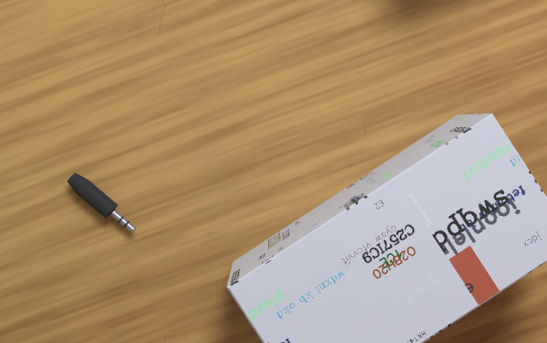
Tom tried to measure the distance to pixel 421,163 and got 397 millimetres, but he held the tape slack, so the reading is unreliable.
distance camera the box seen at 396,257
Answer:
419 millimetres.
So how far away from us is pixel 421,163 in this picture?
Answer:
417 millimetres.
